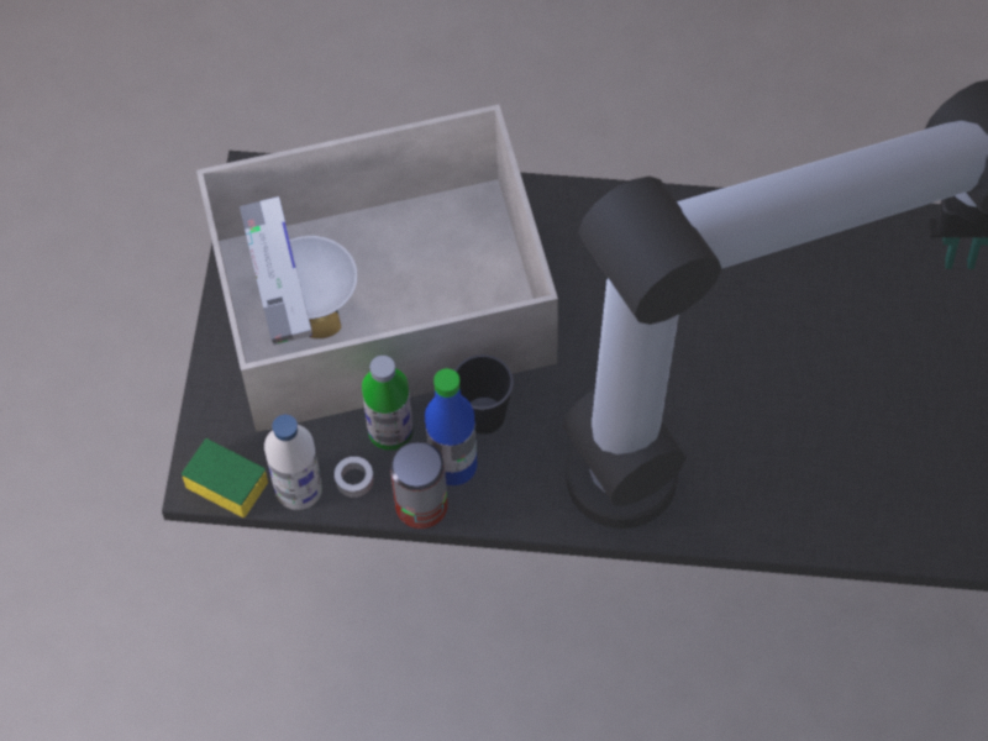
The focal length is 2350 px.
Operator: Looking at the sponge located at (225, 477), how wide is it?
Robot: 0.06 m
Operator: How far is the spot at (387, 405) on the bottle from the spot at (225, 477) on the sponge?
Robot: 0.23 m
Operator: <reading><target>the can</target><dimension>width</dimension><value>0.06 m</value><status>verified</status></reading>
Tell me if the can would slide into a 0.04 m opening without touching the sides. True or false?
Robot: false
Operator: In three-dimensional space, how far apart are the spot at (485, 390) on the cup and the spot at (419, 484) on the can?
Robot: 0.21 m
